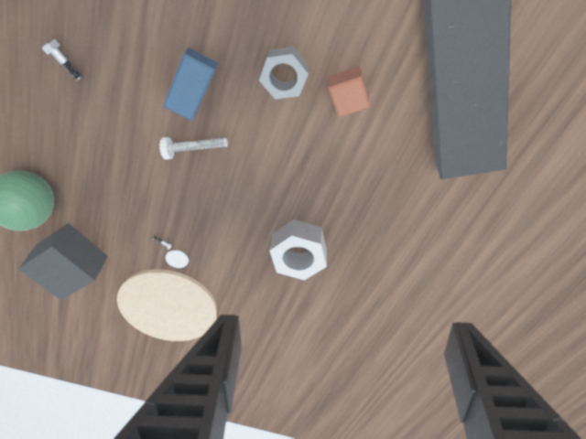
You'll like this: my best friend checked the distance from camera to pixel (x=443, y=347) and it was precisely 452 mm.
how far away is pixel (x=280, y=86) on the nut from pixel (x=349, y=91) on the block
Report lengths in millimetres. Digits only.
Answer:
43
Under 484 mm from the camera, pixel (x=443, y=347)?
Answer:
Yes.
